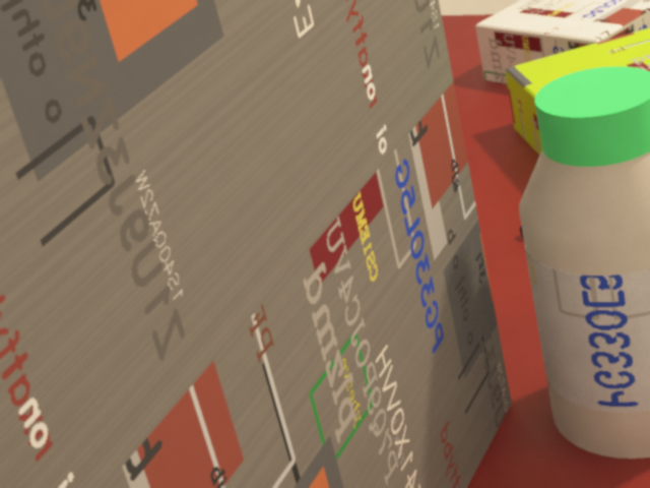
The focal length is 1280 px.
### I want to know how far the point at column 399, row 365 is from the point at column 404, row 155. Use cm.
4.9

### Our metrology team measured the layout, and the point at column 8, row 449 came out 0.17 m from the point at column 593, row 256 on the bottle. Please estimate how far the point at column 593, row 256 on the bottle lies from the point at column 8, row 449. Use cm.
17

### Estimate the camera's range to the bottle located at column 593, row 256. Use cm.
31

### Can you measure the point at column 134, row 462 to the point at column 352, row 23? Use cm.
11.1

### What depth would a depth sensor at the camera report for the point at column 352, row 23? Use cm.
27.3

